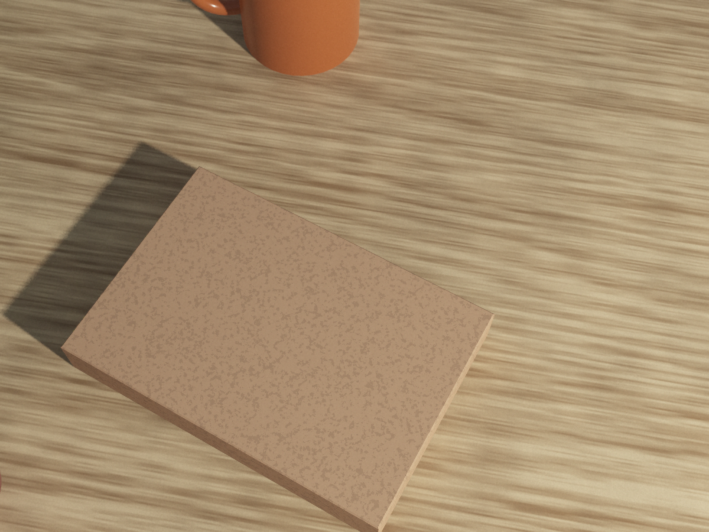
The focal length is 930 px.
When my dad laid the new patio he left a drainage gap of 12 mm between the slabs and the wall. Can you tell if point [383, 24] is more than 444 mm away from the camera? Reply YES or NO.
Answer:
YES
